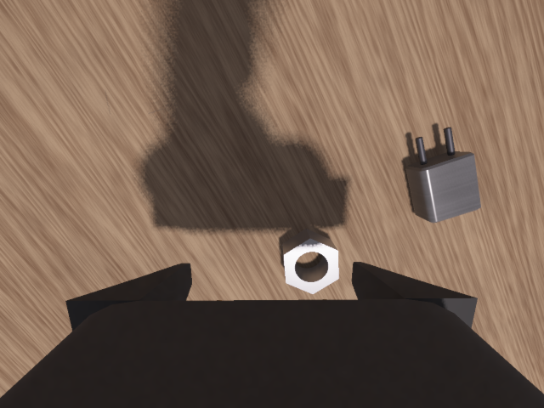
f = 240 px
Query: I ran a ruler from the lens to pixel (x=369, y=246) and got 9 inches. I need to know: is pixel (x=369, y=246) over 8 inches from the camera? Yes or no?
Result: Yes.
